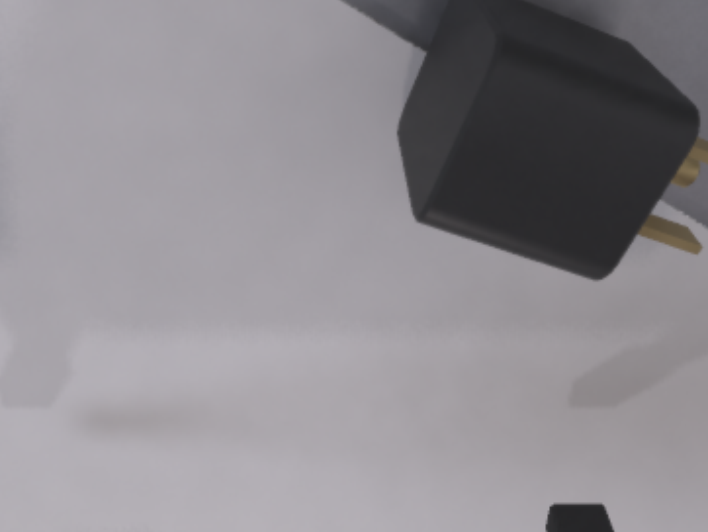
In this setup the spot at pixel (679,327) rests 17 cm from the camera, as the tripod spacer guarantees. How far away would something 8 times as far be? 136 cm
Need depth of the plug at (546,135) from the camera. About 10.8 cm
